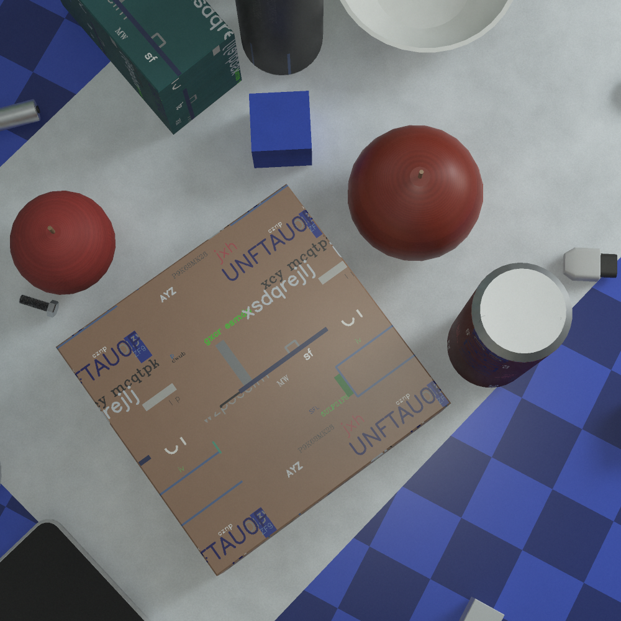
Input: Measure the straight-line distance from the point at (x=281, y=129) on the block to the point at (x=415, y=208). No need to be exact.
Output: Roughly 10 cm.
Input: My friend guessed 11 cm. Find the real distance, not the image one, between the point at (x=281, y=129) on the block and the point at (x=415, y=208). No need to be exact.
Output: Estimated: 10 cm.
